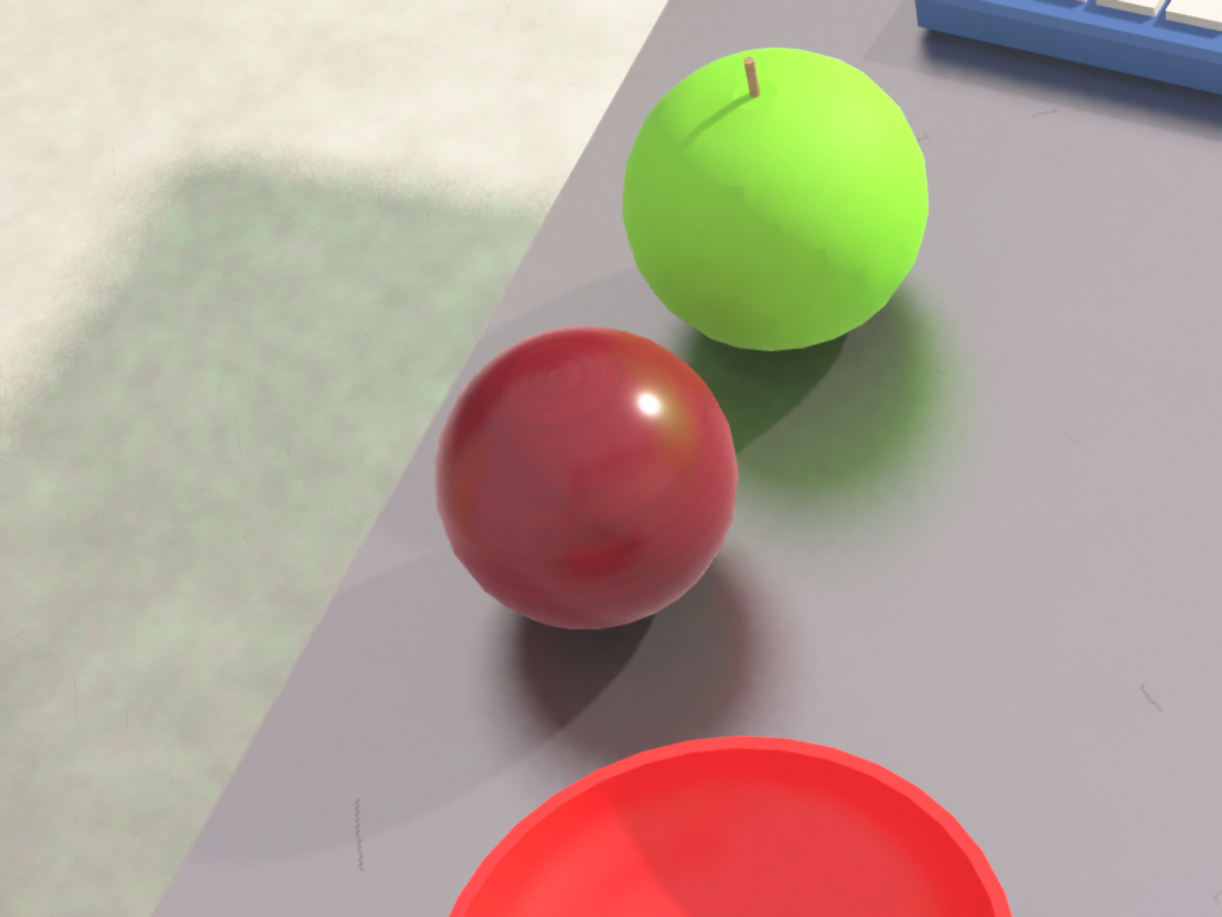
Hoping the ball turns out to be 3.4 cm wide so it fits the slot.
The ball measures 6.5 cm across.
